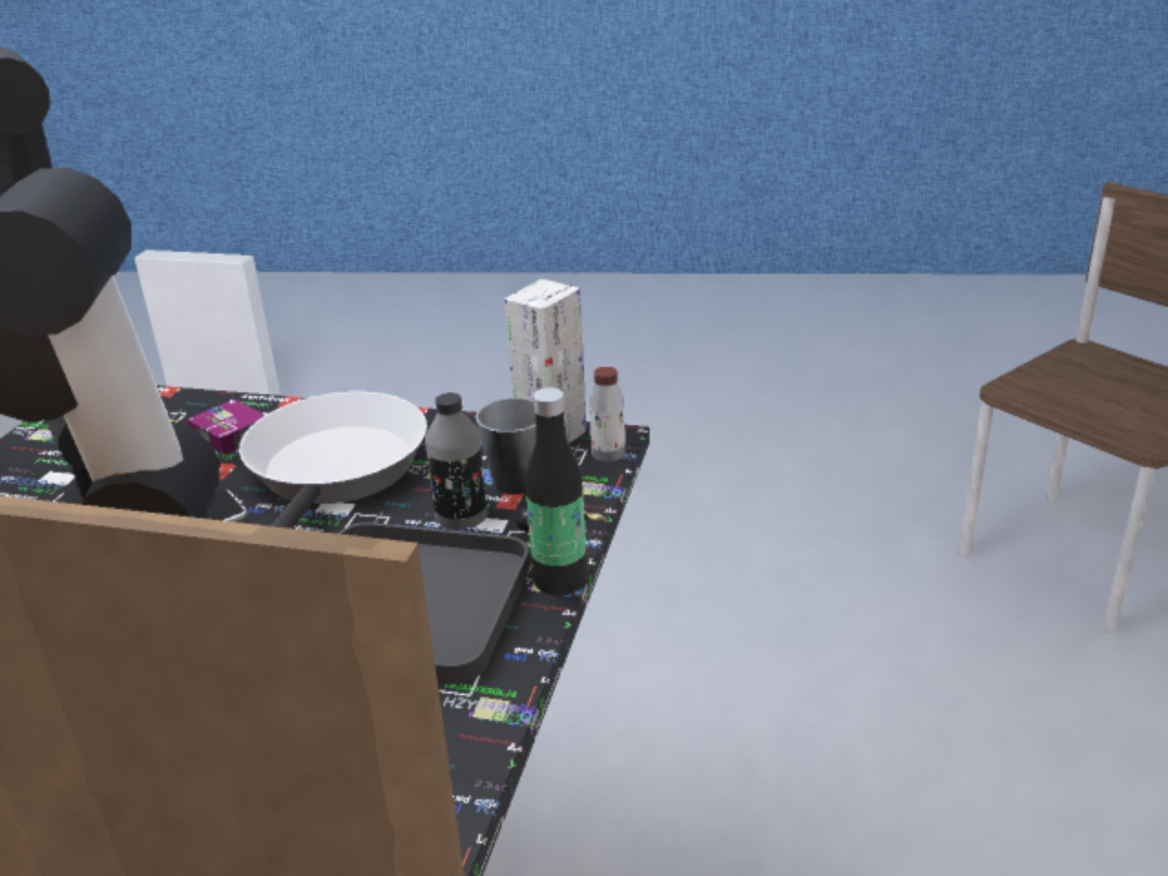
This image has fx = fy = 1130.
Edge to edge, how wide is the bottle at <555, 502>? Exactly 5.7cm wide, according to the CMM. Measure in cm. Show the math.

True size = 5.7 cm (as stated)
Answer: 5.7 cm
